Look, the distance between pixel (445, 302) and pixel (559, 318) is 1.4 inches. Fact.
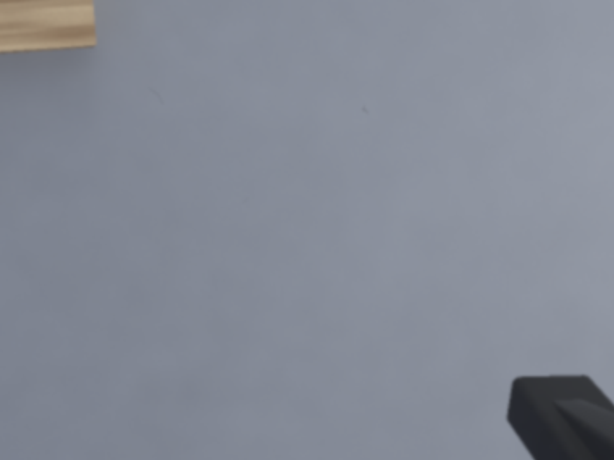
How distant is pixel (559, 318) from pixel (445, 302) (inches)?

1.4

